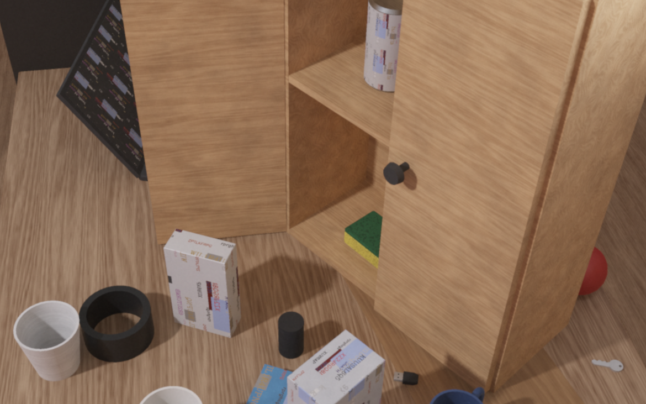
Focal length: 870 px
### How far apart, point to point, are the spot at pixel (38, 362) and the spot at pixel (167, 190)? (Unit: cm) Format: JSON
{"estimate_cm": 30.1}

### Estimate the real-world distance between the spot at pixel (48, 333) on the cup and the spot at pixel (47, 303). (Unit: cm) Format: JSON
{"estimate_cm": 5.1}

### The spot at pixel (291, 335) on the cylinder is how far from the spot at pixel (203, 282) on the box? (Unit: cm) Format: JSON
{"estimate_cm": 13.5}

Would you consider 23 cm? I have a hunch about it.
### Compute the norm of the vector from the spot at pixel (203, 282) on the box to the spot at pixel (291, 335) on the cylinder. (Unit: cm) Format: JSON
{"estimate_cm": 13.5}

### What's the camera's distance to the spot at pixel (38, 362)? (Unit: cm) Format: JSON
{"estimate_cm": 111.2}

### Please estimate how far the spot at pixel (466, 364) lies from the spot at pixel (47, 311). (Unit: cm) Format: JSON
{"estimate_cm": 55.8}

